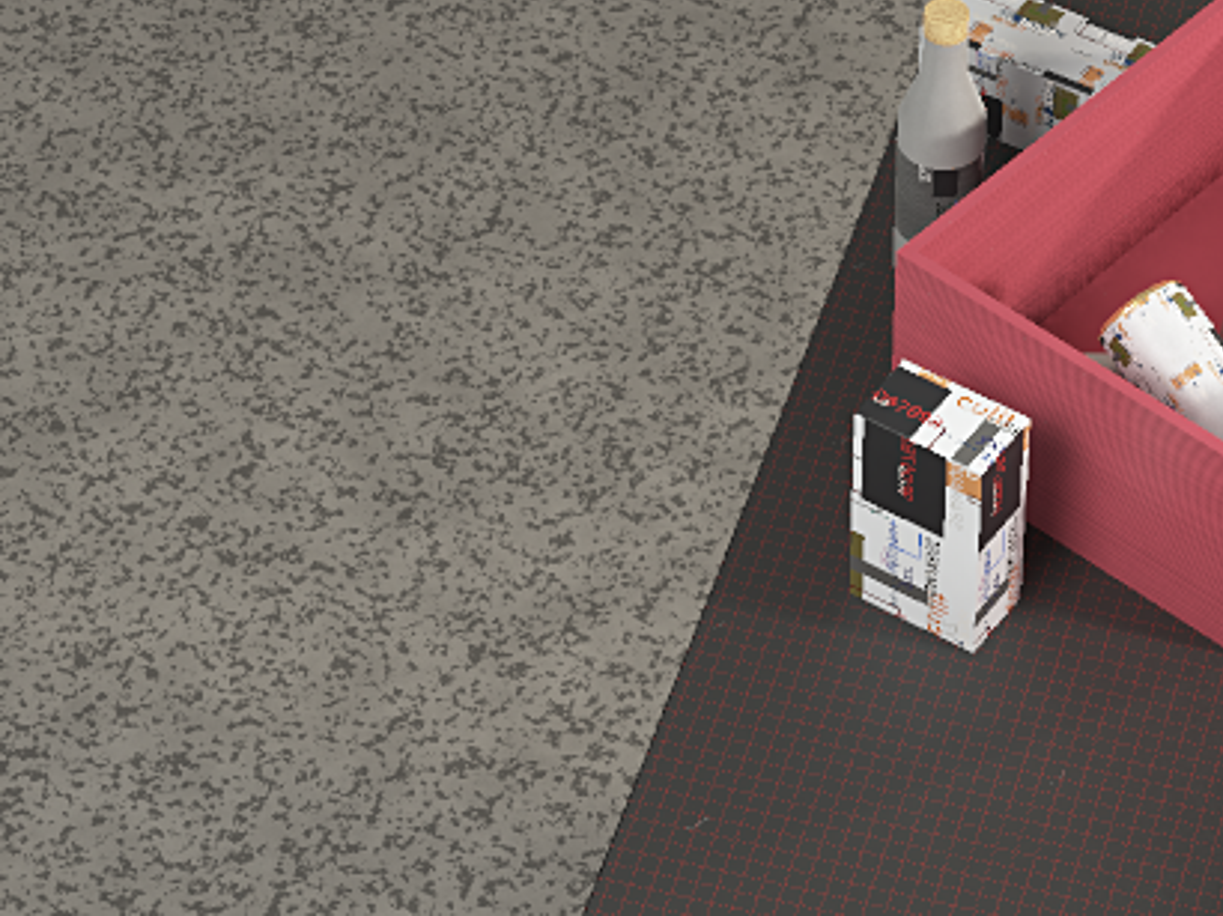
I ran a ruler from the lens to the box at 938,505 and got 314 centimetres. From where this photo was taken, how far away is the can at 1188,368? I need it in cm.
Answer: 321 centimeters
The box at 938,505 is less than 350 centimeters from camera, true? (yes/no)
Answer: yes
